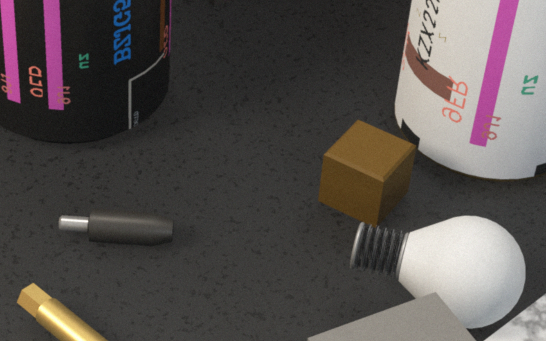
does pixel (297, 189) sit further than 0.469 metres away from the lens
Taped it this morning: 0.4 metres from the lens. No
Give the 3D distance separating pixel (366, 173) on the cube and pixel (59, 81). 0.089 metres
